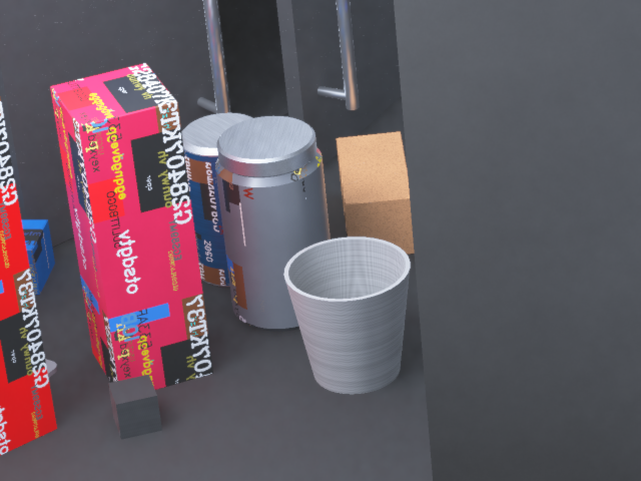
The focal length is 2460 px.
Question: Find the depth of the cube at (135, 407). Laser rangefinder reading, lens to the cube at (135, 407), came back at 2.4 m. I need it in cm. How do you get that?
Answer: Distance = 240.0 cm (from the question)
Answer: 240.0 cm
